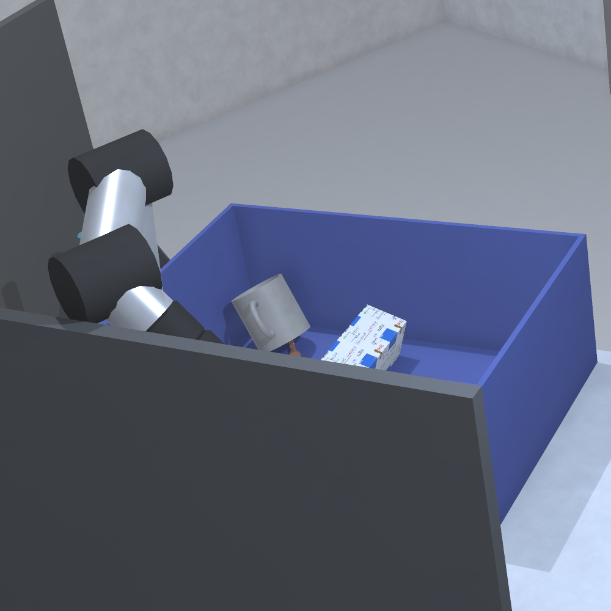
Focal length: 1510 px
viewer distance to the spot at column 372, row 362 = 2.2 metres.
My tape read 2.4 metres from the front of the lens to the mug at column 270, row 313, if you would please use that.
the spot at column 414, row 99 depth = 5.3 metres.
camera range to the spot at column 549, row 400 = 2.1 metres.
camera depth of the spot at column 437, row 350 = 2.4 metres.
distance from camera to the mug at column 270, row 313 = 2.4 metres.
